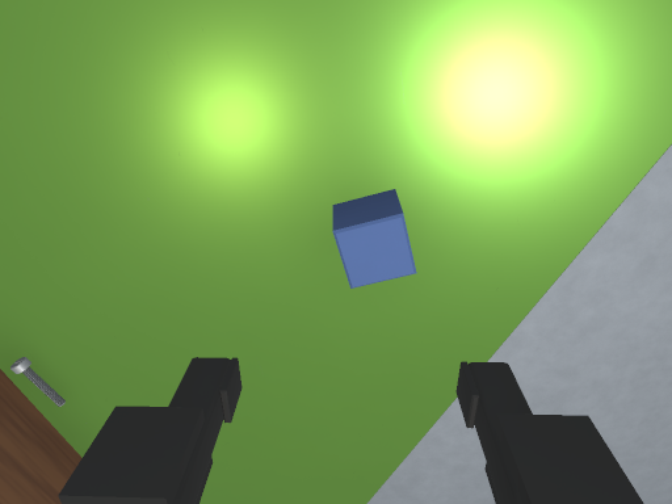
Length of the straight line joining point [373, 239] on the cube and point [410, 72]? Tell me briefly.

7.3cm

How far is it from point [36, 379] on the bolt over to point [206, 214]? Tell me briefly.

15.9cm

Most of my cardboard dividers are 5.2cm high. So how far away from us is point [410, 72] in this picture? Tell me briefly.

About 18.4cm from the camera.

